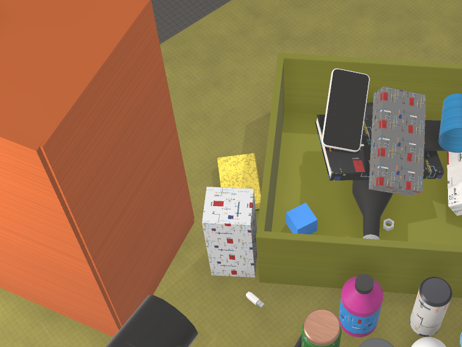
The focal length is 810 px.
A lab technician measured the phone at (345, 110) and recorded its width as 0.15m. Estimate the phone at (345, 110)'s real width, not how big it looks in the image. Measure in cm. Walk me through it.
Actual size = 15.0 cm (given)
So the width is 15.0 cm.
